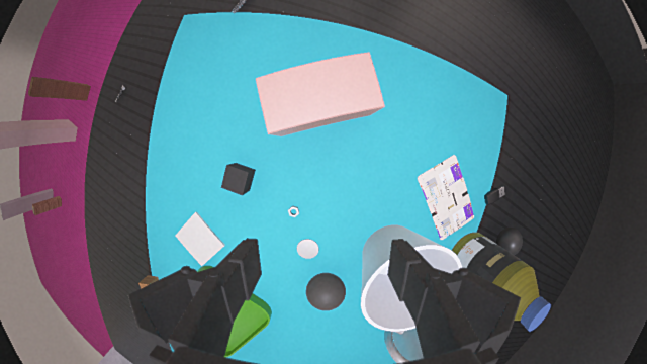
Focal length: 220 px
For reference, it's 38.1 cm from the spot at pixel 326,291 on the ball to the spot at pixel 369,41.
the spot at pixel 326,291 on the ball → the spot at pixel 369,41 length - 38.1 cm
